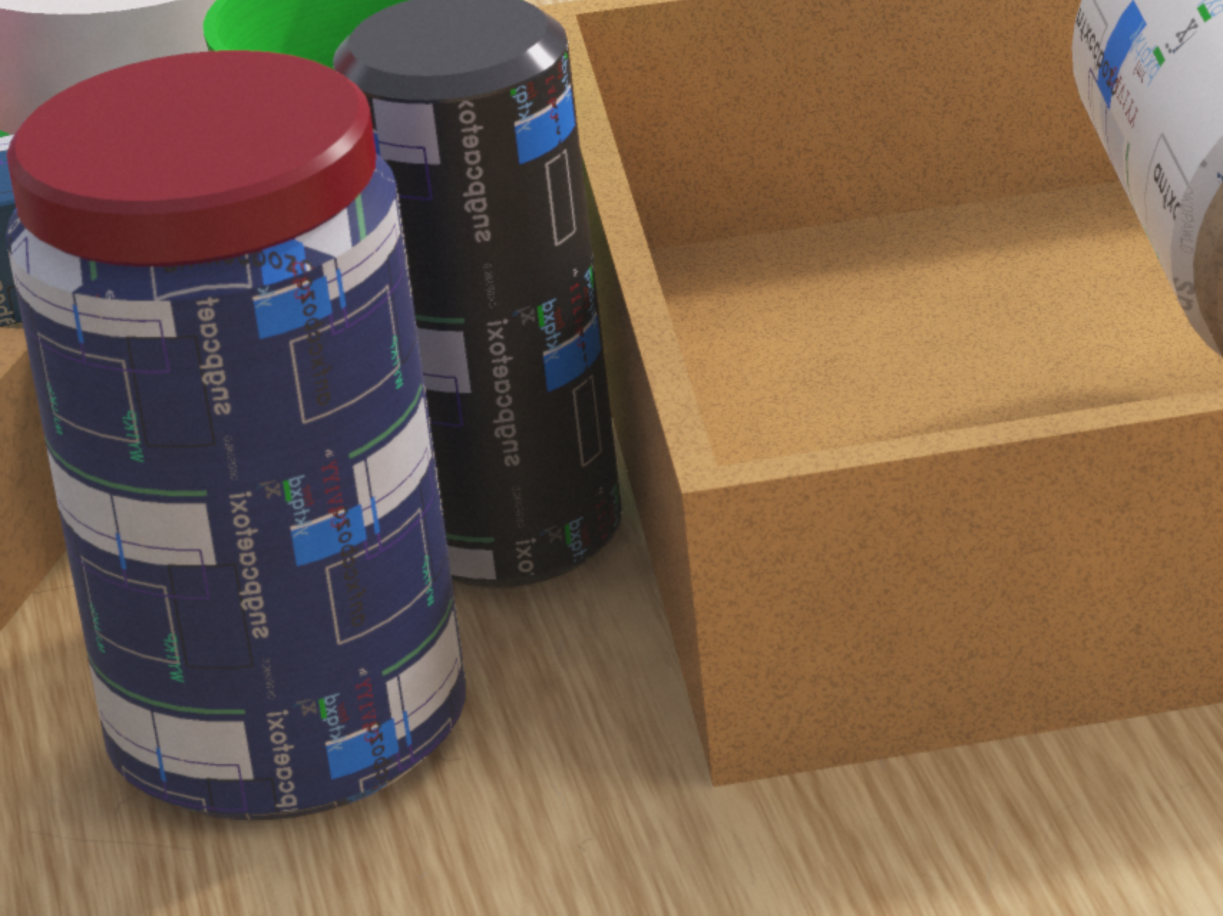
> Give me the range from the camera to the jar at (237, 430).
83 centimetres
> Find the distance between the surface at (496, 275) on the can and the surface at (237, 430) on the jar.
10.3 centimetres
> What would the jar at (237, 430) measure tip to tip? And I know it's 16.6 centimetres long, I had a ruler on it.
16.6 centimetres
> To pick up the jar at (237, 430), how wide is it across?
8 centimetres
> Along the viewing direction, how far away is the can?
91.9 centimetres
